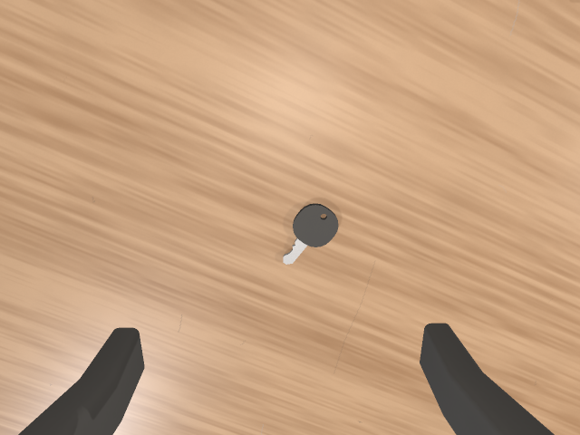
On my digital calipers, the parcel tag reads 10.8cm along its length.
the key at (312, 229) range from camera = 26.2cm
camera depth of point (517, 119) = 24.1cm
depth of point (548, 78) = 23.3cm
